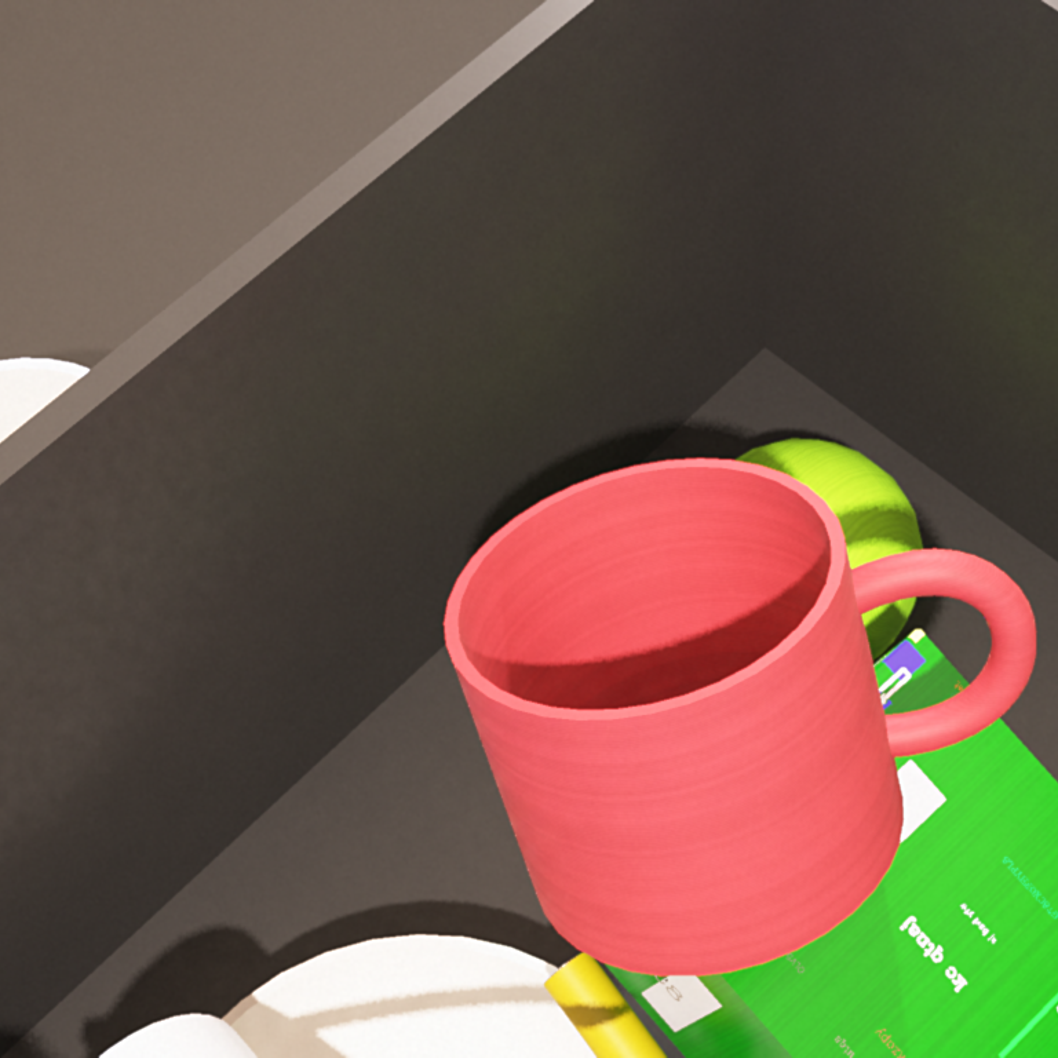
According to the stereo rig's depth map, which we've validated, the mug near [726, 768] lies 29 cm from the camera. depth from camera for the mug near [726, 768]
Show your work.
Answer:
Distance from the camera = 29.0 cm (from the question)
Answer: 29.0 cm
